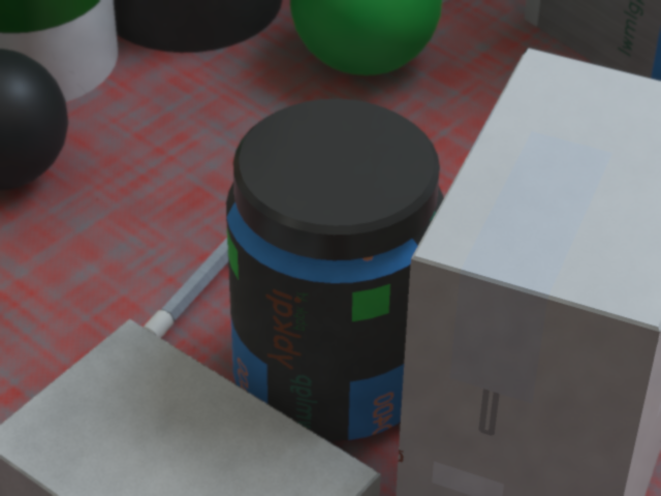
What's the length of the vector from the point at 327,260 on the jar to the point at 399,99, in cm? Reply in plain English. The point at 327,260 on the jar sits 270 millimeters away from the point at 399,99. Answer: Between the point at 327,260 on the jar and the point at 399,99, the distance is 27 centimetres.
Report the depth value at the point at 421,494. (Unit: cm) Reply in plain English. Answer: Measured from the camera, the point at 421,494 is 60 centimetres away.
